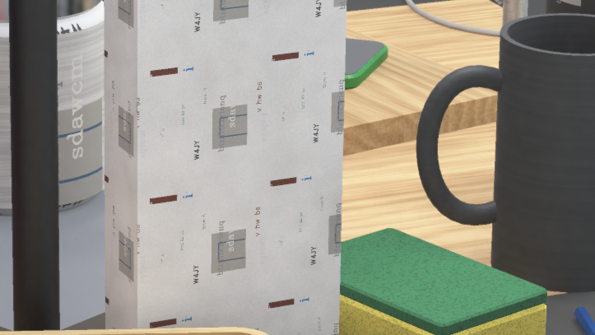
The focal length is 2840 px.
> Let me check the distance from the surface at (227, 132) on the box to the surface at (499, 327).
Around 14.9 centimeters
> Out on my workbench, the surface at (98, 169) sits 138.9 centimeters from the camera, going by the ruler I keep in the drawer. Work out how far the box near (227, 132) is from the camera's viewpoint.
Around 117.4 centimeters
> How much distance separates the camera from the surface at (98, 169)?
138.9 centimeters
